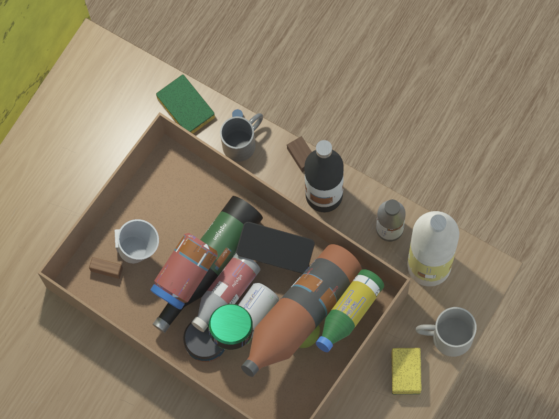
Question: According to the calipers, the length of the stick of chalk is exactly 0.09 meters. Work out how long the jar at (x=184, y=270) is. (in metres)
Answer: 0.13

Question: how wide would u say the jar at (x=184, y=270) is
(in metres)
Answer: 0.08

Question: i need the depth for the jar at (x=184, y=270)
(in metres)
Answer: 3.57

